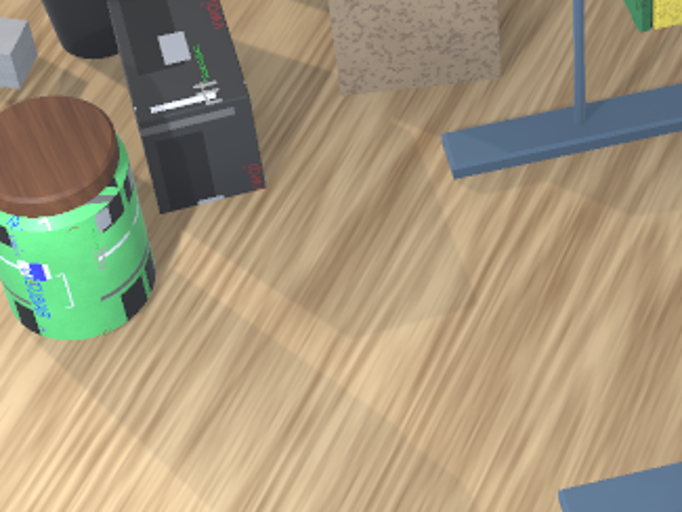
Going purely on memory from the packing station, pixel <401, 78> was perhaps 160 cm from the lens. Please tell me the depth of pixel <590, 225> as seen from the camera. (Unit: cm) 114
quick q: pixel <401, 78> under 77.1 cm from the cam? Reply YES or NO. NO
